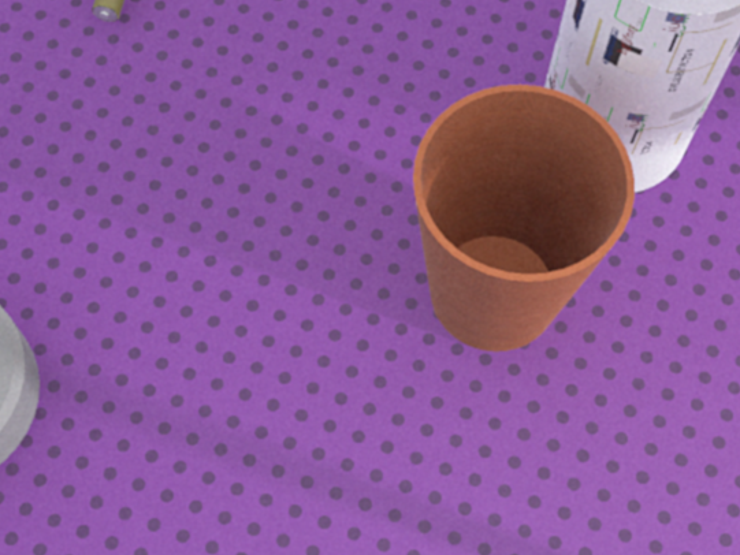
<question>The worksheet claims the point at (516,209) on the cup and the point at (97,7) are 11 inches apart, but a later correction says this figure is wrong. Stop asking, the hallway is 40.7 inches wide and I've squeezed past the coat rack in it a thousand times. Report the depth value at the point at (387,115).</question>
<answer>24.7 inches</answer>
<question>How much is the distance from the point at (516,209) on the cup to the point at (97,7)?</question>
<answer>9.6 inches</answer>
